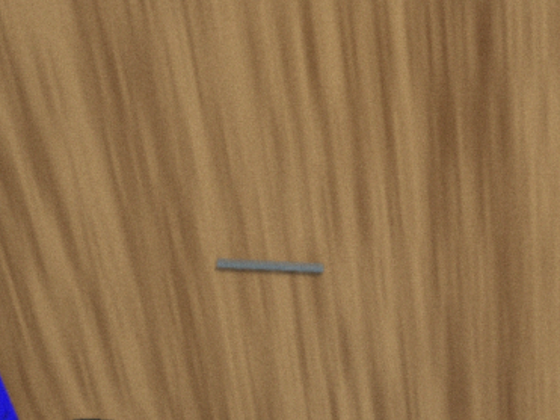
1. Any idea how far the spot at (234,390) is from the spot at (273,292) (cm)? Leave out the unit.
4.9
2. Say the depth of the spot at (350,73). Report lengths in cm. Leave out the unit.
27.8
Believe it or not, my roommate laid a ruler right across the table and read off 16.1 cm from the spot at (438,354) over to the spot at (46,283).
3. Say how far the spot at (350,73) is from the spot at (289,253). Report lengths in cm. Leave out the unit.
7.4
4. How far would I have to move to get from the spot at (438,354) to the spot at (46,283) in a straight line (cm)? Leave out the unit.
16.1
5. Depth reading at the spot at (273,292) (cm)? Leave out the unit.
30.7
